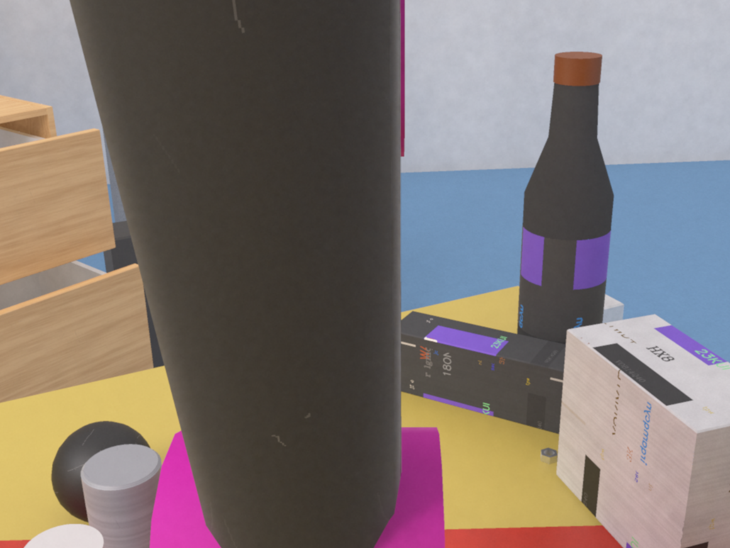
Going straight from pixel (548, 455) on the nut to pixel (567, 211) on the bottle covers 0.158m.
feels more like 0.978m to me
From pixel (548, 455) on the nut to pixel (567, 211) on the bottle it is 0.158m.
